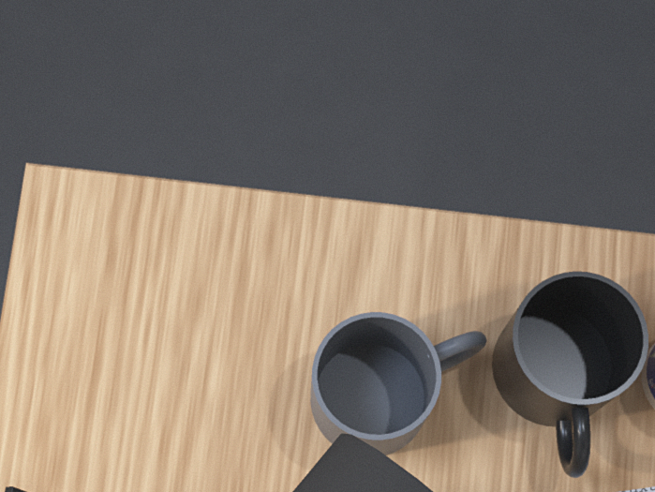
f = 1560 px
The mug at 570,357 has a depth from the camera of 39 inches.
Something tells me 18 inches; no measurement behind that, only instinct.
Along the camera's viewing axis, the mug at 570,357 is 39 inches out.
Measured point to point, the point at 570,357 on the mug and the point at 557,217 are 37 inches apart.
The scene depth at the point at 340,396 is 38 inches.
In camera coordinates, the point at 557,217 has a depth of 75 inches.
